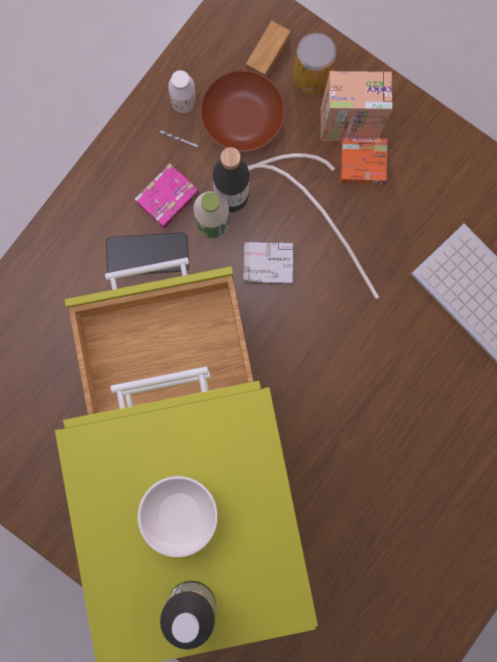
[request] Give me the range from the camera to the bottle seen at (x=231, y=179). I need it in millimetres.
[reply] The camera depth at the bottle seen at (x=231, y=179) is 1482 mm.
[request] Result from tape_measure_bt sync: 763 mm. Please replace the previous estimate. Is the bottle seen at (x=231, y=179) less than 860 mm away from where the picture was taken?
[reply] Yep.
